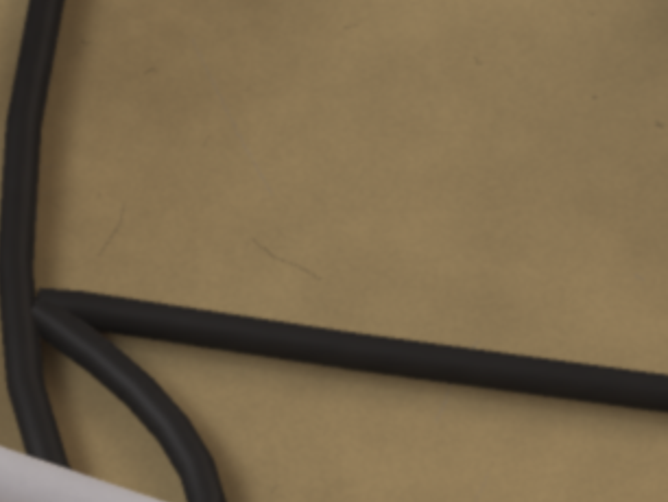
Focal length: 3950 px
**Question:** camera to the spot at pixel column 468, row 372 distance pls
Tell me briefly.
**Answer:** The spot at pixel column 468, row 372 sits about 559 mm away.

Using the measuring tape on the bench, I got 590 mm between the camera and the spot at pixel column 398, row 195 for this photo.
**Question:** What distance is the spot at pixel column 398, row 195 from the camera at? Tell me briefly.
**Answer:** It's 590 mm.

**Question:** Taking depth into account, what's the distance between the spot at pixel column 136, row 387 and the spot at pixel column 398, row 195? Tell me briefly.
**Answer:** 56 mm

